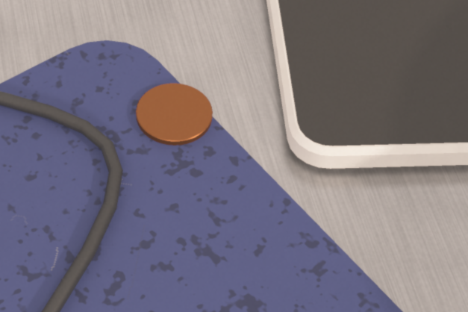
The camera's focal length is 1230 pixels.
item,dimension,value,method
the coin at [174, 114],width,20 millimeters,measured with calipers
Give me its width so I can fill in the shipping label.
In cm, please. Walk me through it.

Actual size ~ 2.0 cm (your figure)
No estimate is needed, so the answer is 2.0 cm.
